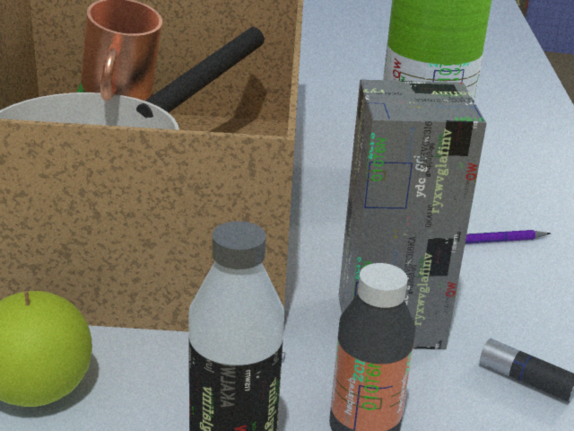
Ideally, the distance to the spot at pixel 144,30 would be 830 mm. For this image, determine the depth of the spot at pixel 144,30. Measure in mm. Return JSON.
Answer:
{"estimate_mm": 885}
